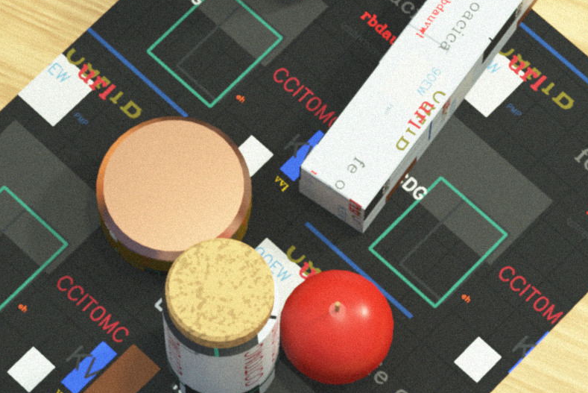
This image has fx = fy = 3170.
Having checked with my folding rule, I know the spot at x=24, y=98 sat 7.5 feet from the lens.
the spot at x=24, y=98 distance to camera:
7.5 feet.
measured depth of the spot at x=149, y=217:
7.2 feet.
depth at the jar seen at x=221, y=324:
6.8 feet.
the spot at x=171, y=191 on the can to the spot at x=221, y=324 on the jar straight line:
0.6 feet.
